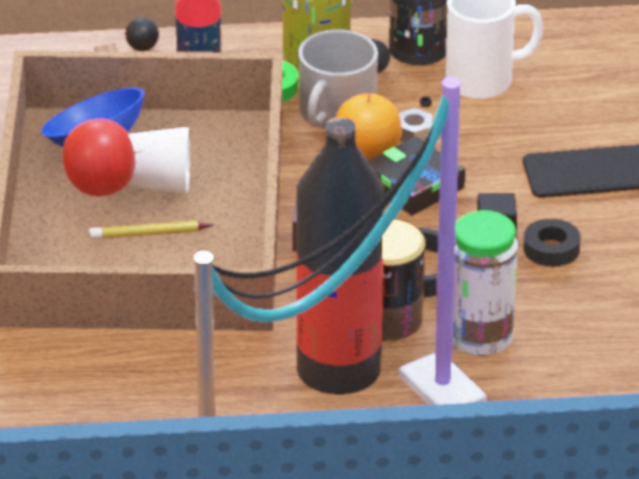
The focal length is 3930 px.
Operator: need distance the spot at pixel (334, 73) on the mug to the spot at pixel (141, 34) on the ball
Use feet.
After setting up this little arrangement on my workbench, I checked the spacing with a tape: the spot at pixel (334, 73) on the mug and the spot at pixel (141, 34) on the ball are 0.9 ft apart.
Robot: 0.9 ft
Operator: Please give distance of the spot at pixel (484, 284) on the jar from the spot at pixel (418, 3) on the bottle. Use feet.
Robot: 1.8 ft
